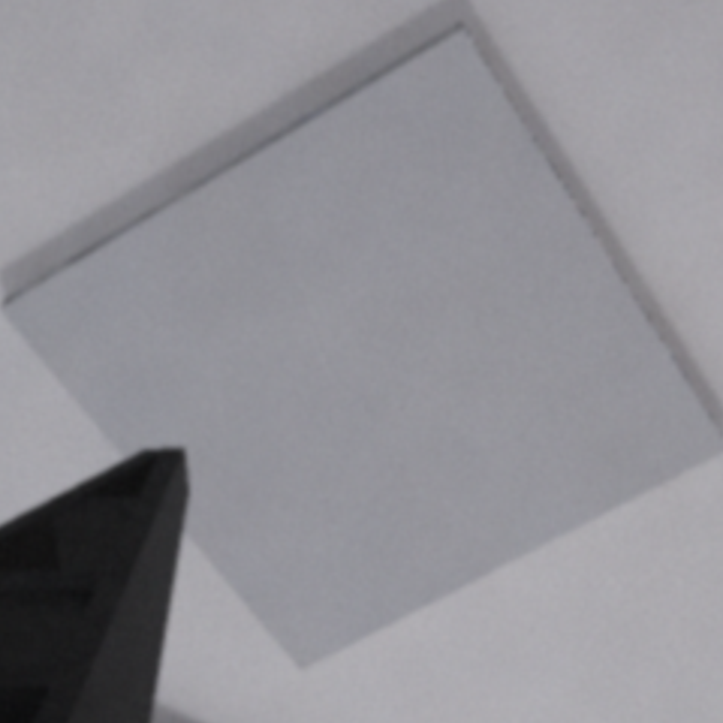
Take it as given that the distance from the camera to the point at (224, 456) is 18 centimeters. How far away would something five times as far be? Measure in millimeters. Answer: 900
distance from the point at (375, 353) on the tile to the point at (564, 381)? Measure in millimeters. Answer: 22
